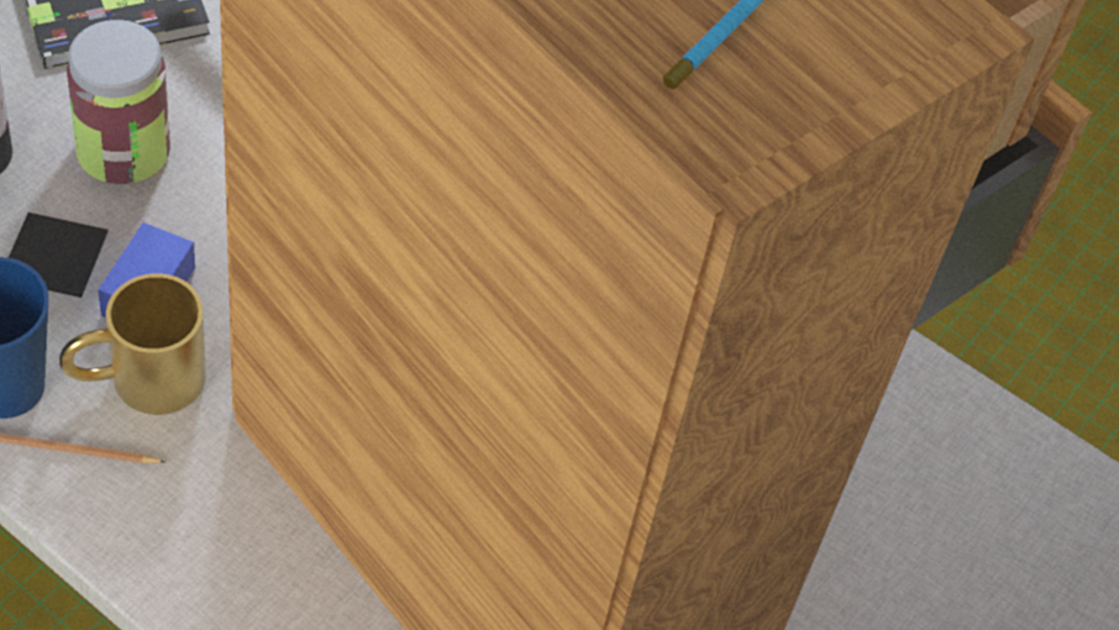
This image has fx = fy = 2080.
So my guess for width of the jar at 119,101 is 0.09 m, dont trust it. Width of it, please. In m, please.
0.07 m.
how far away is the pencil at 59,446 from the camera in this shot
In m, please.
1.46 m.
